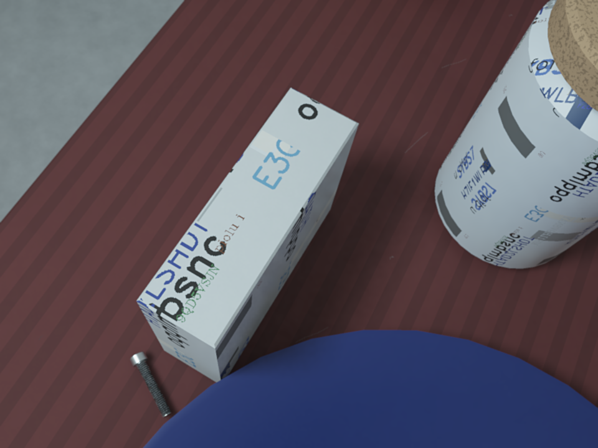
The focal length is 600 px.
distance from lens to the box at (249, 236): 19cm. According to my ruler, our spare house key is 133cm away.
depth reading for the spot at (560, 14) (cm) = 18
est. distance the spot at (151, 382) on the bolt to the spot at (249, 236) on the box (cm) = 9
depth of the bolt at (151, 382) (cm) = 24
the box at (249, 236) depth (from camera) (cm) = 19
